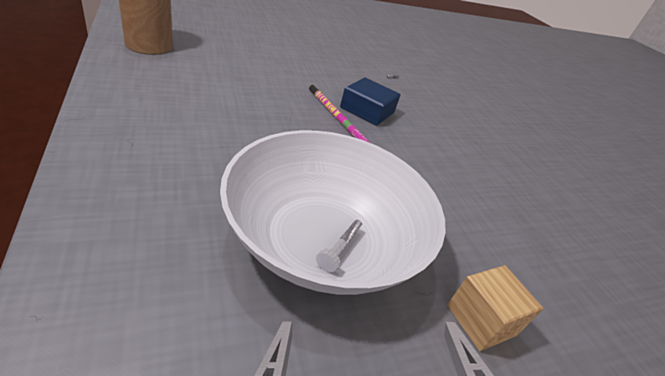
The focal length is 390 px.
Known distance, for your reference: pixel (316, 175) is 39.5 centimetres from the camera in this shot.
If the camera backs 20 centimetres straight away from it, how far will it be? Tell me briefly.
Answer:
That comes to 59.5 centimetres.
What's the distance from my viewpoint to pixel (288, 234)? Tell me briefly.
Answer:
34.7 centimetres.
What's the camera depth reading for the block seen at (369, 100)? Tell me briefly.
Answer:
That's 52.7 centimetres.
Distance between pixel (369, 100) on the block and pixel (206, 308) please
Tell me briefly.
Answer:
35 centimetres
